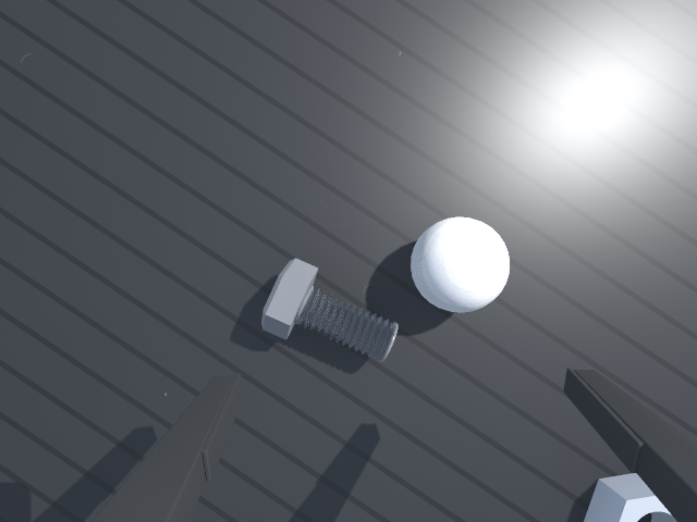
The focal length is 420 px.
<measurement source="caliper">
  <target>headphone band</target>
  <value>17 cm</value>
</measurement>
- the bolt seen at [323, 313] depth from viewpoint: 18 cm.
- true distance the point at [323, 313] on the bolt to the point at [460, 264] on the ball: 6 cm.
